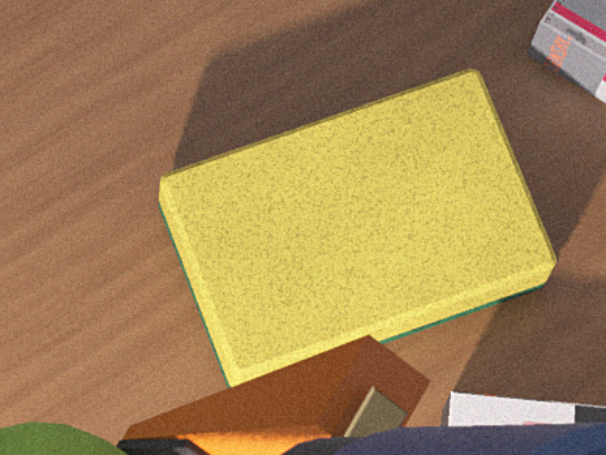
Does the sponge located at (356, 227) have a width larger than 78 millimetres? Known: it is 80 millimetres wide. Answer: yes
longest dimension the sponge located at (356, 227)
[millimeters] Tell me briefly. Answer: 120 millimetres end to end.
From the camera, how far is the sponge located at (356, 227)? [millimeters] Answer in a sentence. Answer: It's 997 millimetres away.
